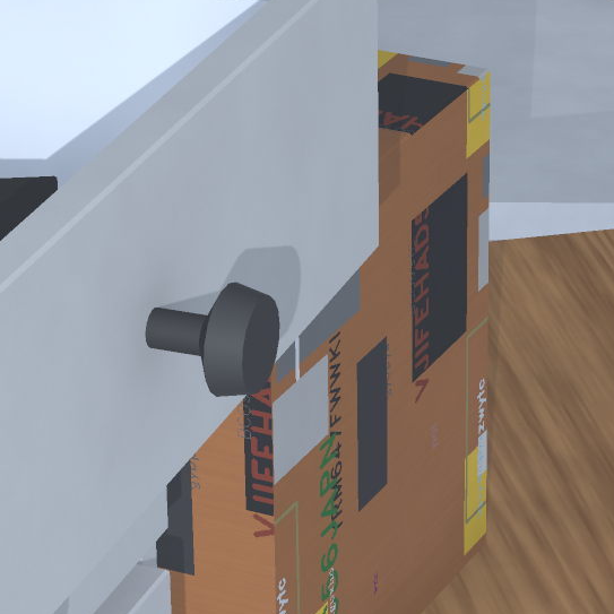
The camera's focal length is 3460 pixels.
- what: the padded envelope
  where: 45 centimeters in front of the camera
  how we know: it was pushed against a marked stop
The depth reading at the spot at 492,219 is 225 centimeters.
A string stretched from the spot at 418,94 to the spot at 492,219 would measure 108 centimeters.
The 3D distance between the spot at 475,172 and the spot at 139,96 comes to 24 centimeters.
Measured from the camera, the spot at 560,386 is 140 centimeters away.
